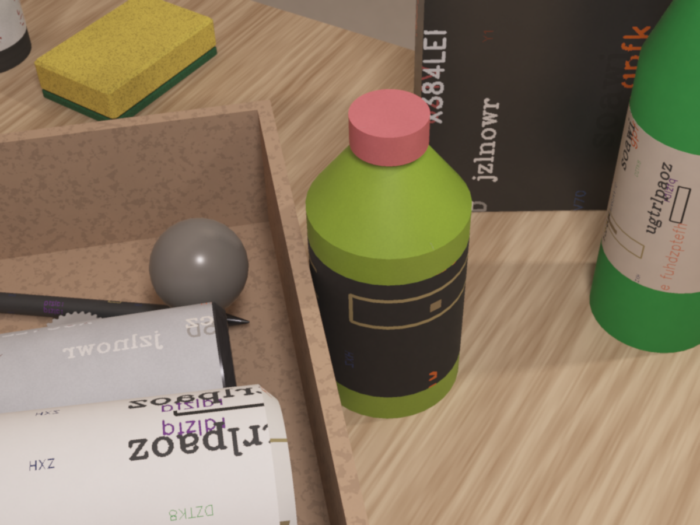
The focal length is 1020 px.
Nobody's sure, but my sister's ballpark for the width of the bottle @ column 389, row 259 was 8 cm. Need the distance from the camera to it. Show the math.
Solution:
Actual size ≈ 6.3 cm
Endpoints: (308, 254), (468, 254)
Apparent size = 468 - 308 = 160 px
Distance = focal length * actual size / apparent size = 1020 * 6.3 / 160 = 40.2 cm
